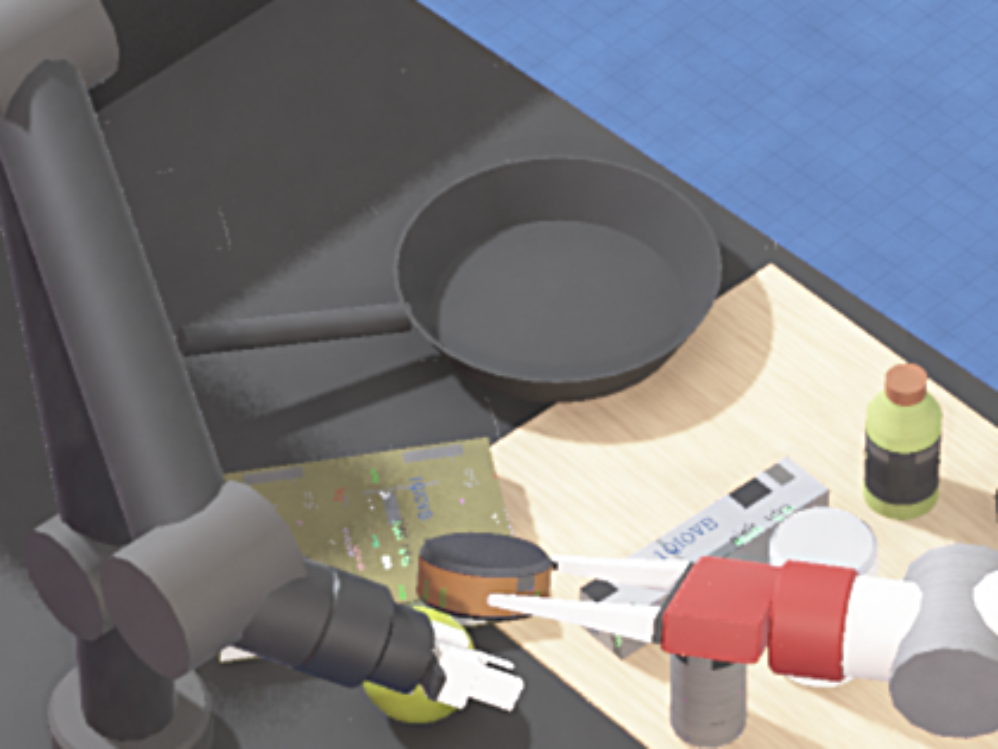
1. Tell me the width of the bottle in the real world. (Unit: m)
About 0.05 metres.
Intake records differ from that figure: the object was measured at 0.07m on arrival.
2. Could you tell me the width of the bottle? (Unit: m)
0.07 metres.
